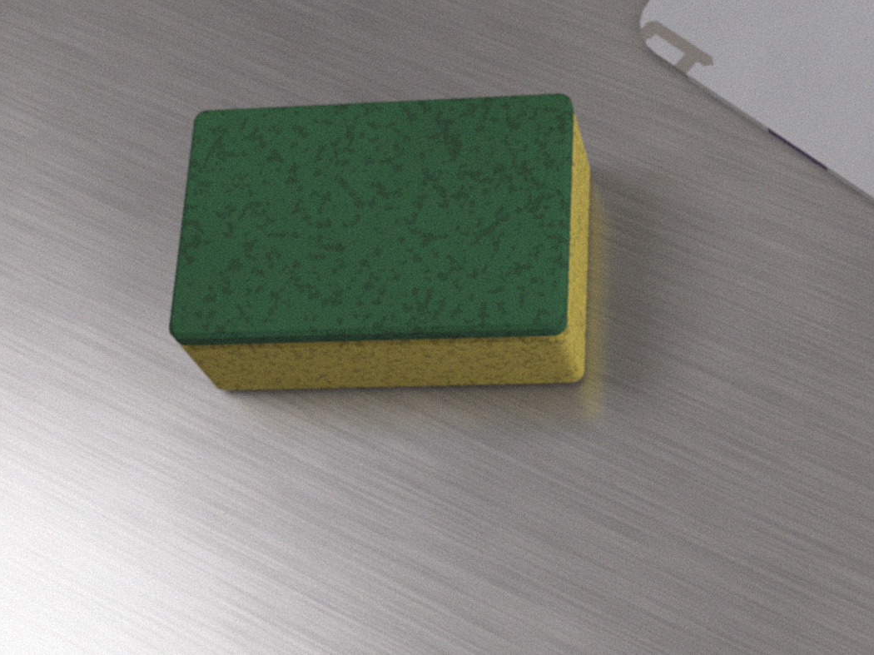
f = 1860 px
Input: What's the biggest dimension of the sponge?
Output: It's about 9.3cm long.
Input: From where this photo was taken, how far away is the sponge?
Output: The camera is 41.4cm from the sponge.
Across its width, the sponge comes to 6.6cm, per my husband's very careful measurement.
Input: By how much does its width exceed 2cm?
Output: It works out to 4.6cm.
